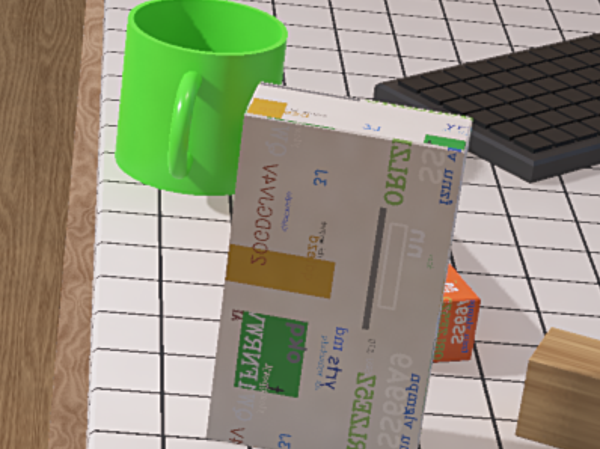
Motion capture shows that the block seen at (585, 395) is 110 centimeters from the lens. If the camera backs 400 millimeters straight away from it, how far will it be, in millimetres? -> 1500
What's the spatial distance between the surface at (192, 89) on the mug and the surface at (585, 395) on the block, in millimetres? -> 292
